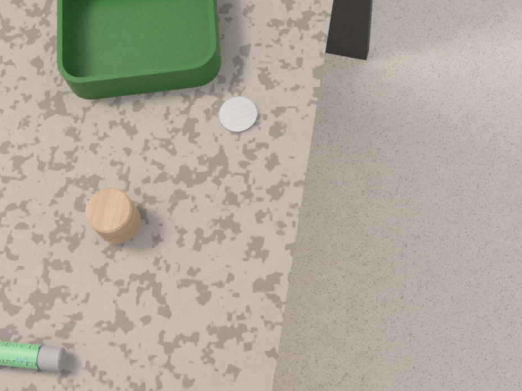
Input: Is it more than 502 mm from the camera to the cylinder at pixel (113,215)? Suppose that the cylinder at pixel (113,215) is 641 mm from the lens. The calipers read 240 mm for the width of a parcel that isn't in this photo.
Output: yep
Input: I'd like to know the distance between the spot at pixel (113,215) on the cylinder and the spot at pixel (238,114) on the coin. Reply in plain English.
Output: Between the spot at pixel (113,215) on the cylinder and the spot at pixel (238,114) on the coin, the distance is 137 mm.
